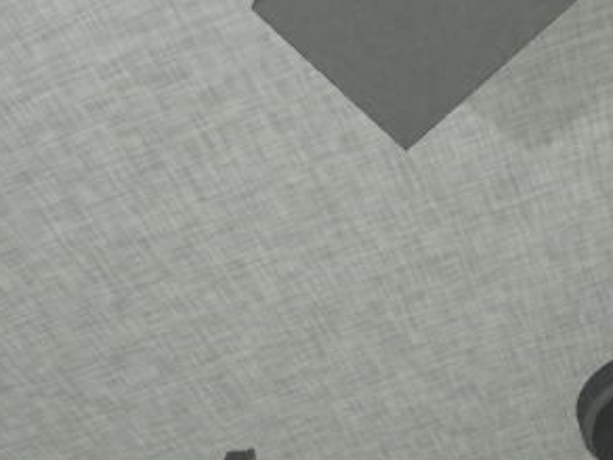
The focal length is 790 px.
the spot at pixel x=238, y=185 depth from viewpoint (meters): 0.4
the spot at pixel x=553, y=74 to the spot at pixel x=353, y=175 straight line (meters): 0.11
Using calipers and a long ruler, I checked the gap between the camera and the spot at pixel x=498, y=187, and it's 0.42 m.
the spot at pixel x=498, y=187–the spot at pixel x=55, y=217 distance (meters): 0.24
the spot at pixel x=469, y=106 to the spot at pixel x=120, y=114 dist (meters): 0.17
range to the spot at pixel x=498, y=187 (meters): 0.42
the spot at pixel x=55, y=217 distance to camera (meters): 0.45
